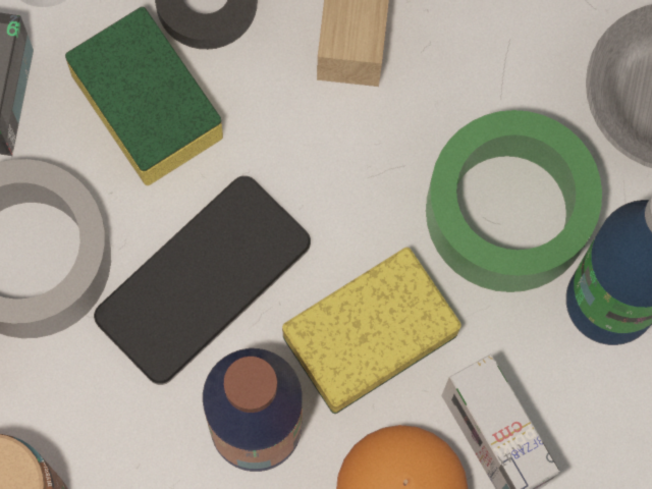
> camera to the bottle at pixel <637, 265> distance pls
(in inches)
About 44.2 inches.
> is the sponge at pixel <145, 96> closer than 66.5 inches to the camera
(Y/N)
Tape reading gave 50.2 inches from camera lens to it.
Y.
